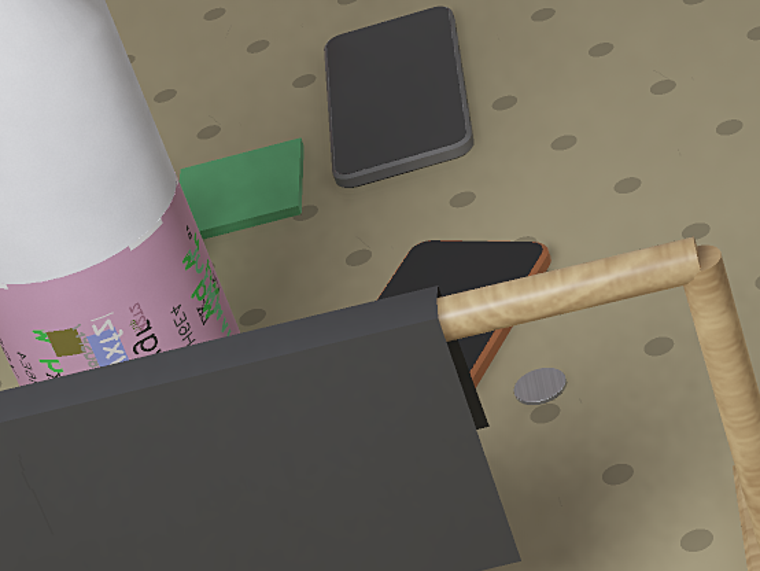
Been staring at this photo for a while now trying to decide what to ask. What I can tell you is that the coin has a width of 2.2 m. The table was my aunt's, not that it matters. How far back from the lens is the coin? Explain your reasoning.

2.2 m can't be right, so I'll go by the picture.
Physical size ~ 2.2 cm
Edges: (514, 394), (565, 378)
Apparent size = sqrt((565 - 514)**2 + (394 - 378)**2) = 53 px
Focal length ~ 2720 px
Distance = focal length * physical size / apparent size = 2720 * 2.2 / 53 = 112.9 cm
